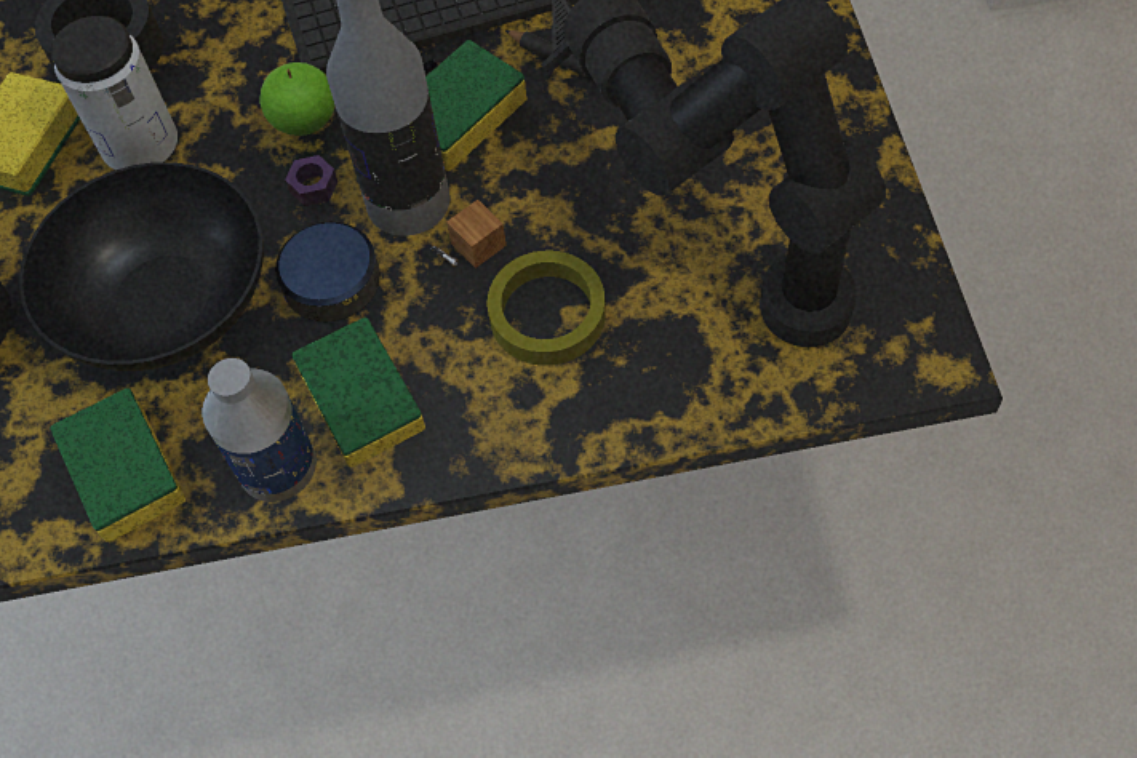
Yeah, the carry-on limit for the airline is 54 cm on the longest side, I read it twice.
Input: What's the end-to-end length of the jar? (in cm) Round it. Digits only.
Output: 14
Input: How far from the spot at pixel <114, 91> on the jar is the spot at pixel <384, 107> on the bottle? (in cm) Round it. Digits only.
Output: 26
